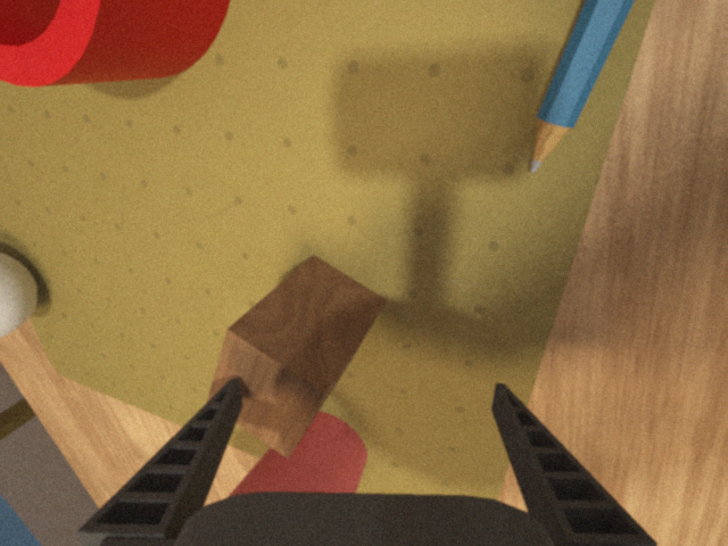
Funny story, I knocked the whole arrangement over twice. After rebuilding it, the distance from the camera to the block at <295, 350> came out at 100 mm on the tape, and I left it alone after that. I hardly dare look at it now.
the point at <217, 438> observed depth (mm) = 88
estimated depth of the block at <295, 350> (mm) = 100
